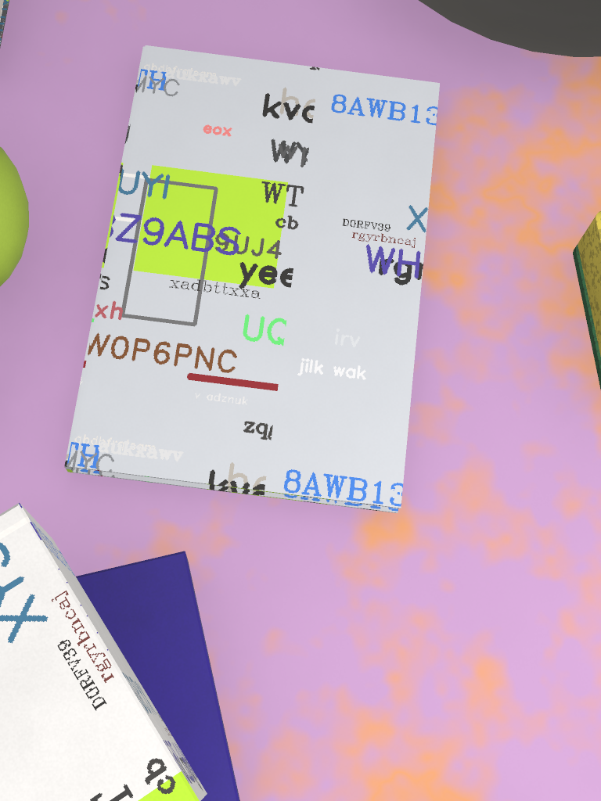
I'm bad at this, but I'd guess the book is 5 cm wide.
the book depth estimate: 41 cm
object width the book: 12 cm
